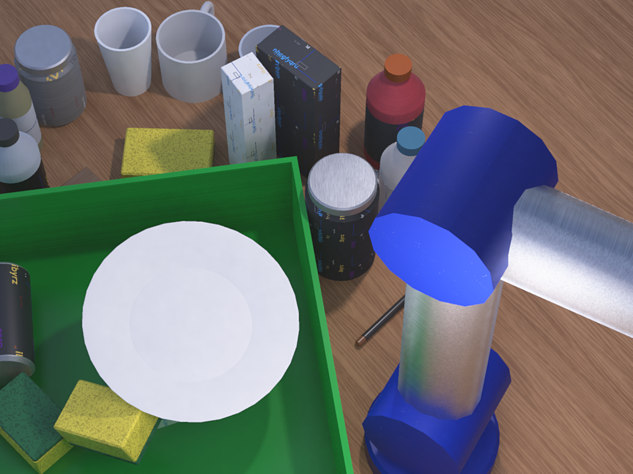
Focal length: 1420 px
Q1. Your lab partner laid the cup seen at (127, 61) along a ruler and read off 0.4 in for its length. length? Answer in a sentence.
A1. It looks closer to 0.4 ft, so I'd double-check that 0.4 in.

